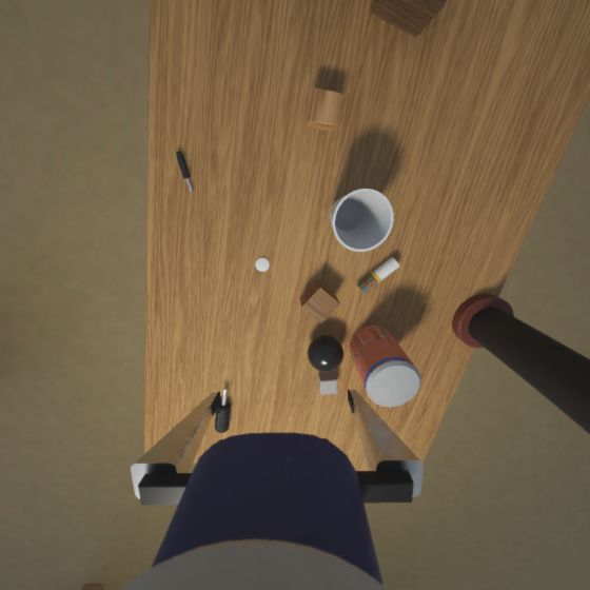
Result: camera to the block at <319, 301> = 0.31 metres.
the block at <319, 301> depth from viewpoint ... 0.31 metres
